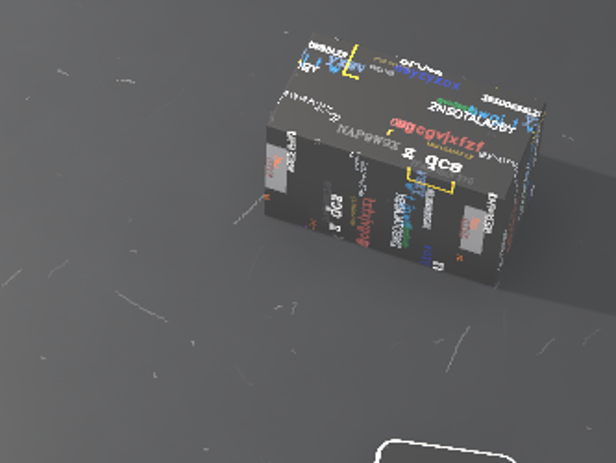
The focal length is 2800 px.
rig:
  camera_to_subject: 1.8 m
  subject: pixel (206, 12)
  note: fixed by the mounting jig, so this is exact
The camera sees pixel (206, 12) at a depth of 1.8 m.
